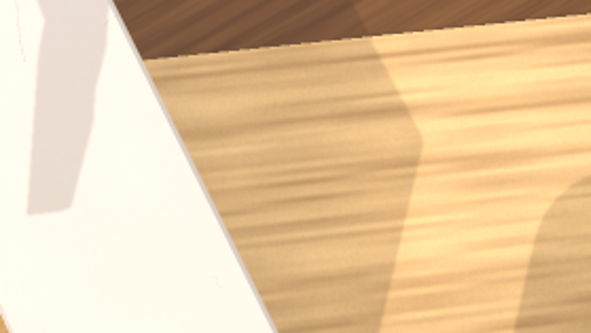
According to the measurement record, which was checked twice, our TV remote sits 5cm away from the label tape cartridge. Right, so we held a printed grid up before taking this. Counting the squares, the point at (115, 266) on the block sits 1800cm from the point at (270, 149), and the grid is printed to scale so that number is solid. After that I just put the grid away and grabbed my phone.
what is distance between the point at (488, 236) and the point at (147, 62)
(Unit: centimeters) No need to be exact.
9cm

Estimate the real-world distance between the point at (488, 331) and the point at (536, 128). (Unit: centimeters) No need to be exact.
5cm

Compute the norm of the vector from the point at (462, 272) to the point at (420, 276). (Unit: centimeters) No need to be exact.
1cm

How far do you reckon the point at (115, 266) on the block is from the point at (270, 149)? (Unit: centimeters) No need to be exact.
About 7cm, going by the photo. Is 1800cm a typo?

